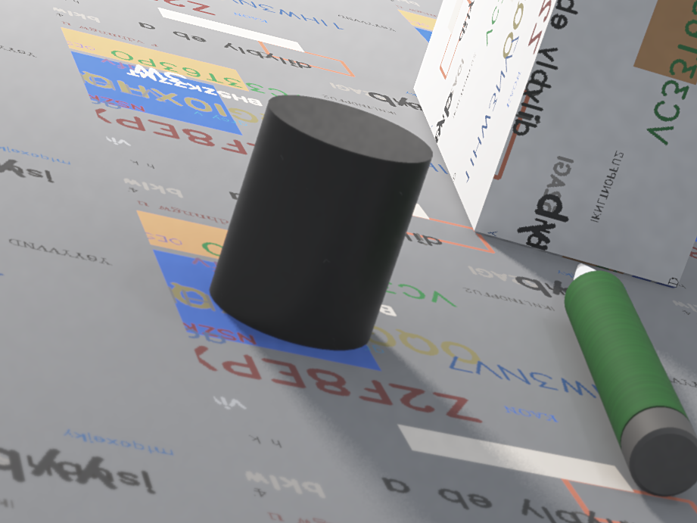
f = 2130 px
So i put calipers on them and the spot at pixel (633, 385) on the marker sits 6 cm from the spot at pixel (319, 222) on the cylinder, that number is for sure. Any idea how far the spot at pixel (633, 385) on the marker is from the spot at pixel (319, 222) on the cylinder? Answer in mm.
60 mm.
